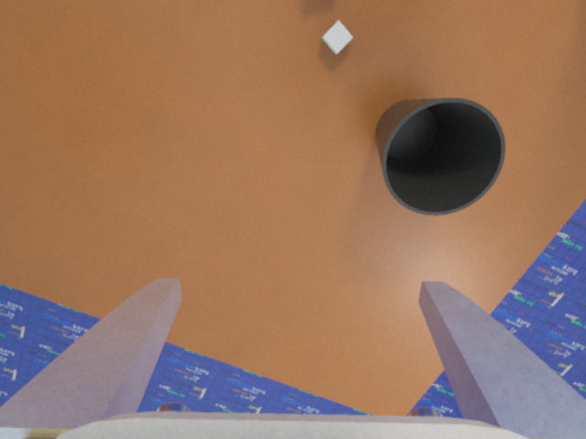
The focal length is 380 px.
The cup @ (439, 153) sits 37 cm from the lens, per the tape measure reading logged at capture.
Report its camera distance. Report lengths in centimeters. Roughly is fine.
37 cm
